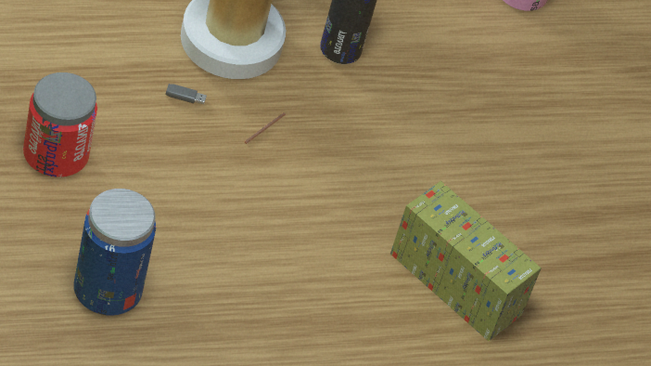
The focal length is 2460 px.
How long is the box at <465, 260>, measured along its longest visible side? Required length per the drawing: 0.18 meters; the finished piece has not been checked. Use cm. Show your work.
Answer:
Depth: about 283.7 cm
Opposite edges: (405, 207), (523, 312)
Size in the image = sqrt((523 - 405)^2 + (312 - 207)^2) = 158 px
True size = depth * size in the image / focal length = 283.7 * 158 / 2460 = 18.2 cm
